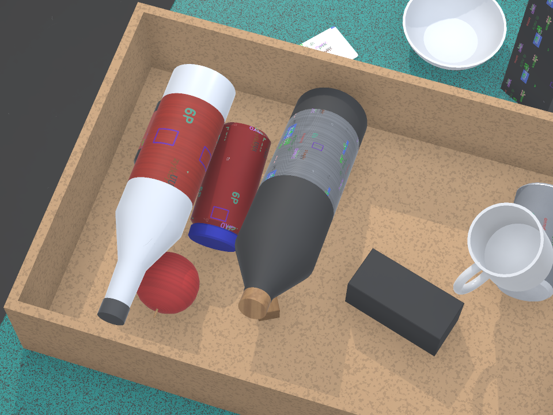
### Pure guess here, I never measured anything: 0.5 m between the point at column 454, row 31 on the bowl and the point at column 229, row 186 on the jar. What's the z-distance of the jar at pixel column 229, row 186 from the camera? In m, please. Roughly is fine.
1.4 m

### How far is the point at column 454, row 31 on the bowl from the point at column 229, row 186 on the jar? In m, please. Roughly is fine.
0.4 m

